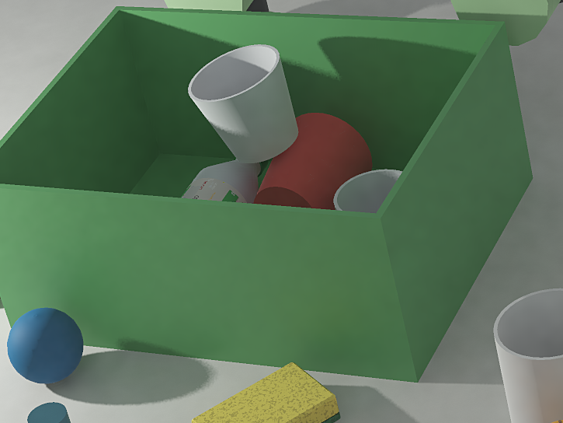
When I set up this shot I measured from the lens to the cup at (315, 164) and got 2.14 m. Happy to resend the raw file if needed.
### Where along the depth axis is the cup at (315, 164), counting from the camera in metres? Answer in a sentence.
The stated value is 2.14 m.

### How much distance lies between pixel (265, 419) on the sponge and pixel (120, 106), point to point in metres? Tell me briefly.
0.46 m

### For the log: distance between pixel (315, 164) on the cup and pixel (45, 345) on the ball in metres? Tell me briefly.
Straight line: 0.3 m.

